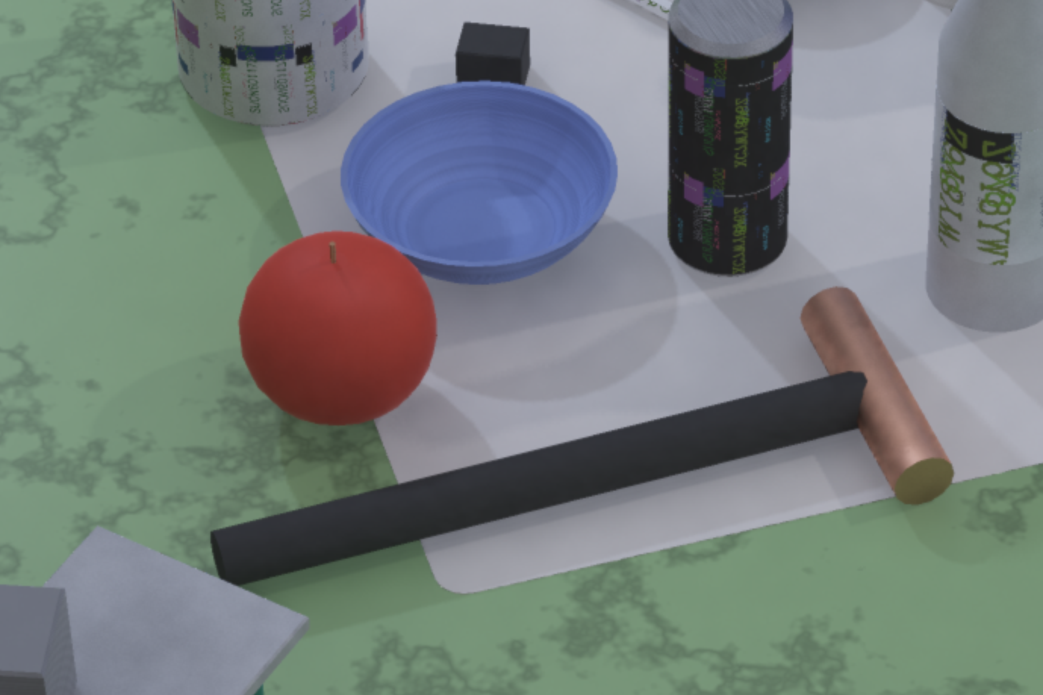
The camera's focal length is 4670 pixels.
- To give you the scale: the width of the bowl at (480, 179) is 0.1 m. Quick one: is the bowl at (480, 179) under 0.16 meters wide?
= yes
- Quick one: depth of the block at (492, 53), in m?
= 1.76
